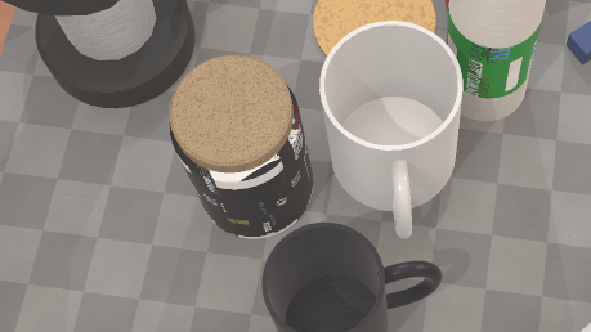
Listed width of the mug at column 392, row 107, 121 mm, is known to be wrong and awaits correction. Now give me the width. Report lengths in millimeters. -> roughly 87mm
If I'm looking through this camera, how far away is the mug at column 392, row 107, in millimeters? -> roughly 816mm
